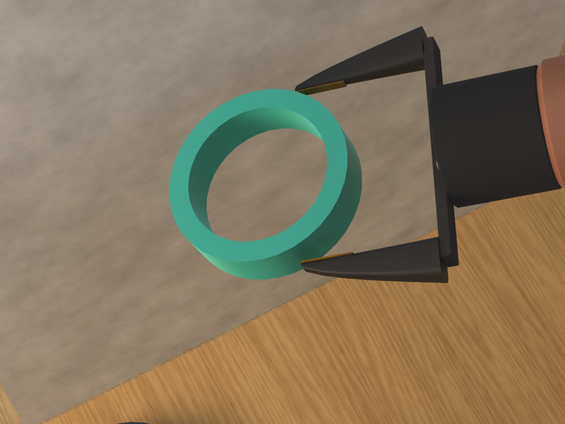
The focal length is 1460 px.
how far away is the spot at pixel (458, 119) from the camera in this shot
69.3 centimeters
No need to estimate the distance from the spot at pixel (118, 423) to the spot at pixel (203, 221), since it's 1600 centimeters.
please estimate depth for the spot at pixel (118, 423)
100.9 centimeters
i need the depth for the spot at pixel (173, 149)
128.9 centimeters
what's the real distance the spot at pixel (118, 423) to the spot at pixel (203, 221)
About 29.9 centimeters, going by the photo. Is 1600 centimeters a typo?
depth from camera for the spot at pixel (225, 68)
121 centimeters
